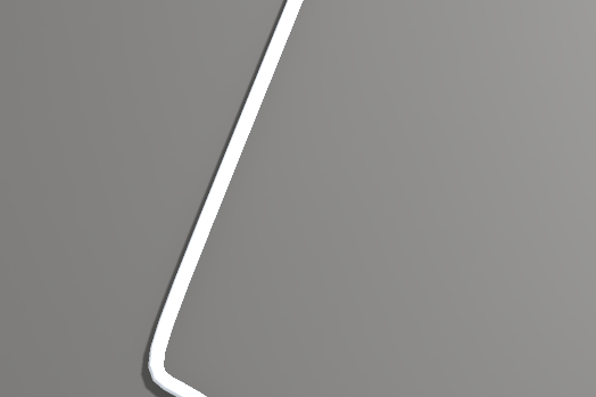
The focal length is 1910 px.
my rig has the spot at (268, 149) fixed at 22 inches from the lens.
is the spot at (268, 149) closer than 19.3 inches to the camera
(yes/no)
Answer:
No
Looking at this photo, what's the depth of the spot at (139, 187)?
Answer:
Approximately 21.9 inches
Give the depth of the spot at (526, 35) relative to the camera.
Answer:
Approximately 22.4 inches
